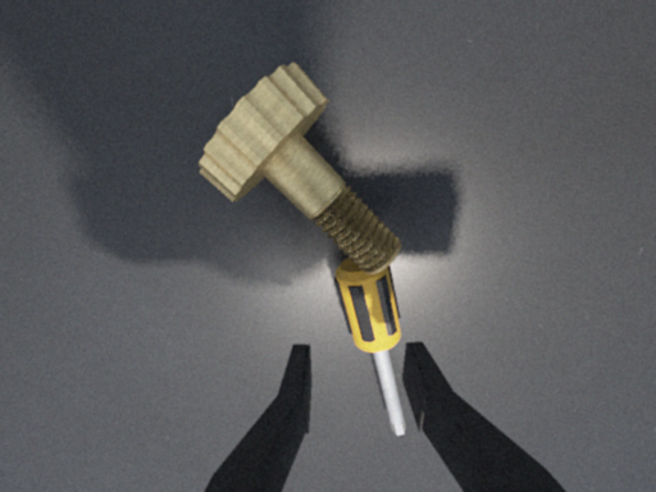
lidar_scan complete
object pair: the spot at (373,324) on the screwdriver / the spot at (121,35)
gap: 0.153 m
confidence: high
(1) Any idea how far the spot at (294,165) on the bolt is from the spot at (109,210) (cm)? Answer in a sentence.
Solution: I get 9.9 cm.
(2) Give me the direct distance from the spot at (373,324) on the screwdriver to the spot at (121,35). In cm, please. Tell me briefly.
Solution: Using the given value, 15.3 cm.
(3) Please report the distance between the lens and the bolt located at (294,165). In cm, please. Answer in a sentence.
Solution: The camera is 8.6 cm from the bolt located at (294,165).
